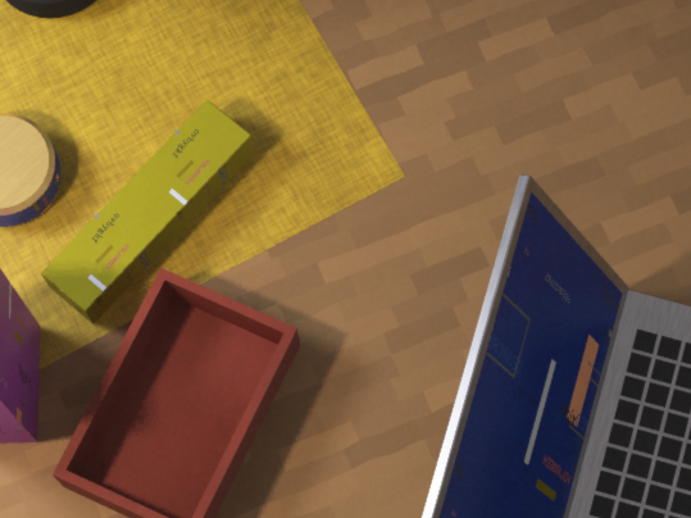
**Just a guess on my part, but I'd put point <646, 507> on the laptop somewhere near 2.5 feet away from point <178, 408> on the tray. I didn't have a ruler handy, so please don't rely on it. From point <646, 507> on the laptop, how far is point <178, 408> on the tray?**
About 1.2 feet

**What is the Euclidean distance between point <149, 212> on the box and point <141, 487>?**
About 0.7 feet

